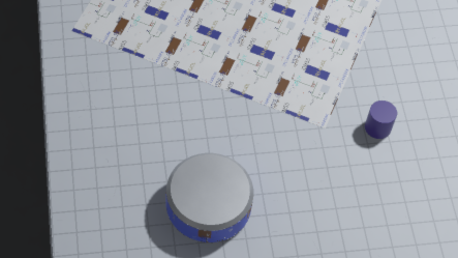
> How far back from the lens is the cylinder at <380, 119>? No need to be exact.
Roughly 42 inches
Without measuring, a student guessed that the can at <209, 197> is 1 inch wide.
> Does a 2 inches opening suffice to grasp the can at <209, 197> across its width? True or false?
False
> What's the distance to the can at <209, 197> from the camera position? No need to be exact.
Roughly 40 inches
